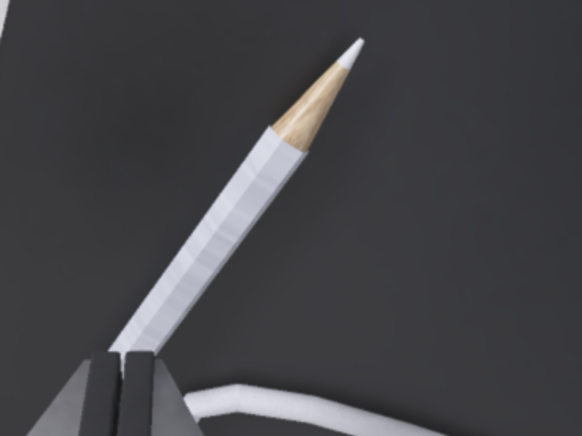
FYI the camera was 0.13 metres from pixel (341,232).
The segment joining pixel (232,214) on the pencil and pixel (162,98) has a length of 0.021 metres.
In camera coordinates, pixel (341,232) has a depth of 0.13 metres.
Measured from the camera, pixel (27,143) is 0.115 metres away.
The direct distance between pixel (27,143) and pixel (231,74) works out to 0.033 metres.
